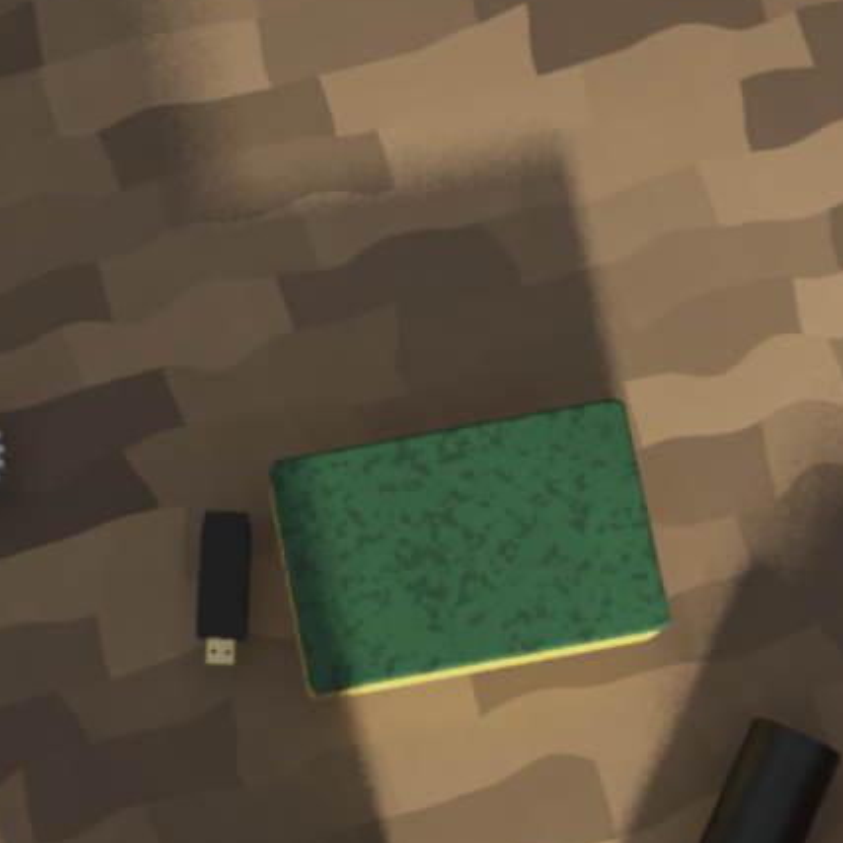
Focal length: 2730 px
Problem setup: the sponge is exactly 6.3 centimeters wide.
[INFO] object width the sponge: 6.3 centimeters.
